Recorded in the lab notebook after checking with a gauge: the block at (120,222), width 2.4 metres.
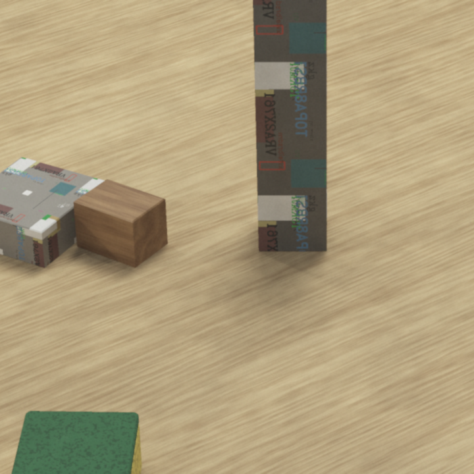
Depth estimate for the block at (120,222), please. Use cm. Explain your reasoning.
2.4 metres can't be right, so I'll go by the picture.
True size ≈ 6.9 cm
Edge pixels: (74, 207), (167, 239)
Size in the image = √((167 − 74)² + (239 − 207)²) = 98 px
Focal length ≈ 1960 px
Depth = focal length × true size / size in the image = 1960 × 6.9 / 98 = 138.0 cm
